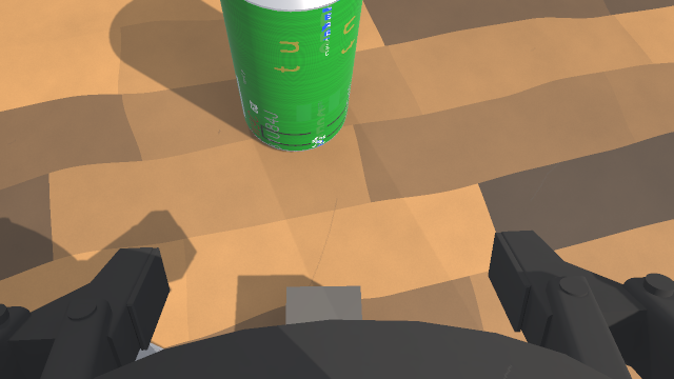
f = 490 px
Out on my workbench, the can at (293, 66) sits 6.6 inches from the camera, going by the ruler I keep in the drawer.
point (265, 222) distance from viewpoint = 8.2 inches
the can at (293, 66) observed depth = 6.6 inches
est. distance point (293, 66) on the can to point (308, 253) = 3.1 inches
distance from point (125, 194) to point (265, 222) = 2.5 inches
